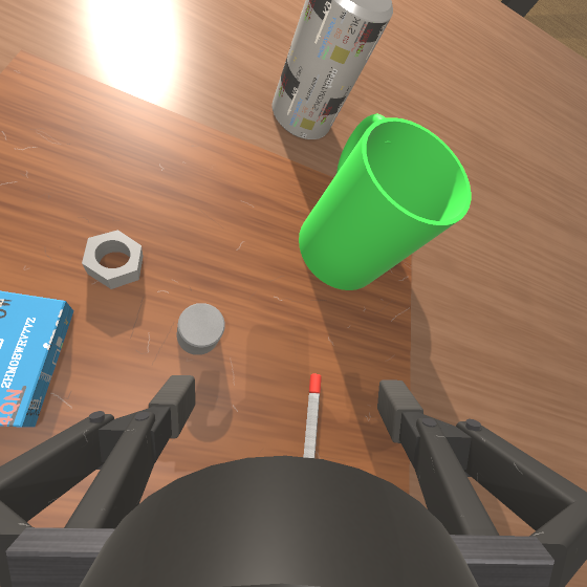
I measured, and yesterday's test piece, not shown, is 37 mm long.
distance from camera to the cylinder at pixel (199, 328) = 208 mm
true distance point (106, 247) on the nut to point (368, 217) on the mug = 177 mm
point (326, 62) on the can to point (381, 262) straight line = 171 mm
